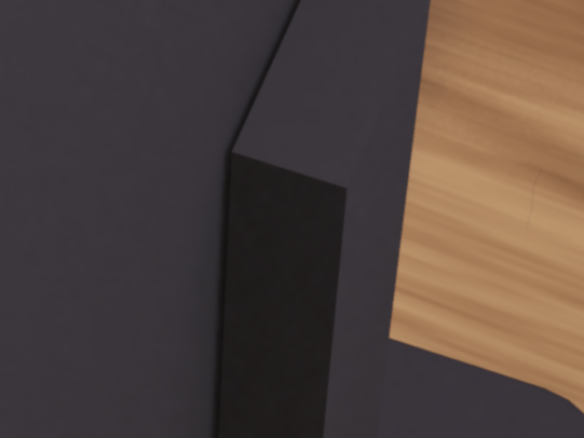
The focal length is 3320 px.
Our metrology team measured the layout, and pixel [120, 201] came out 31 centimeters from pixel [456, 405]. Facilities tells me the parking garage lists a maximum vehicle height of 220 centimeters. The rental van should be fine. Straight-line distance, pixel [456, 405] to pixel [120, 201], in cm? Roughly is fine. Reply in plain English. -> It comes to 31 centimeters.
